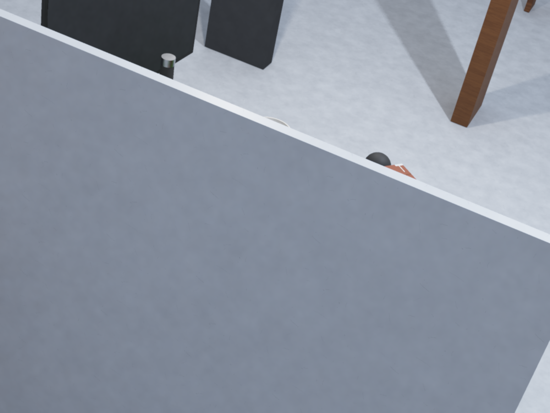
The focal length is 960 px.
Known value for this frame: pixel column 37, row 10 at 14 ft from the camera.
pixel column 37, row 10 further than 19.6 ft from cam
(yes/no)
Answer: no
